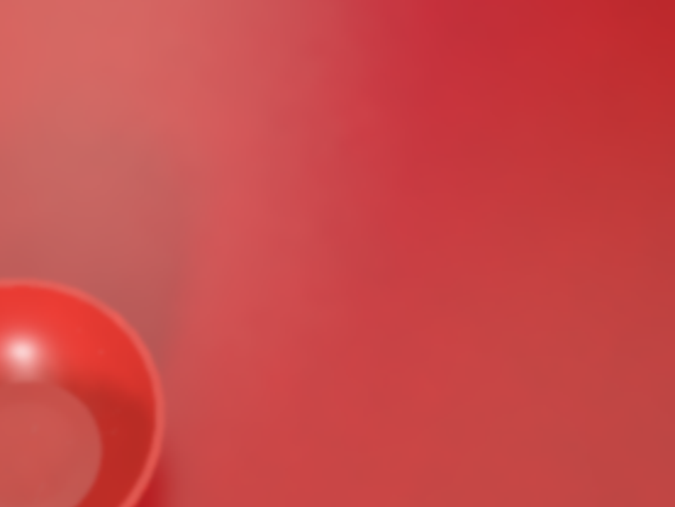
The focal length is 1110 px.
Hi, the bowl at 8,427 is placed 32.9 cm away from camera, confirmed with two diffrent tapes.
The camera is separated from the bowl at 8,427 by 32.9 cm.
